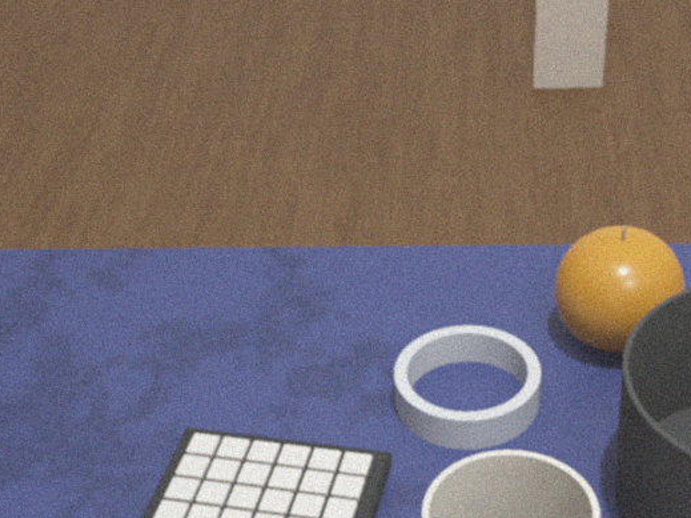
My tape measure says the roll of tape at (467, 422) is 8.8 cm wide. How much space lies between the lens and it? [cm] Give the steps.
Actual span = 8.8 cm (as stated)
Endpoints: (396, 388), (539, 388)
Apparent span = 539 − 396 = 143 px
Focal length ≈ 1270 px
Distance from the camera = focal length × actual span / apparent span = 1270 × 8.8 / 143 = 78.2 cm
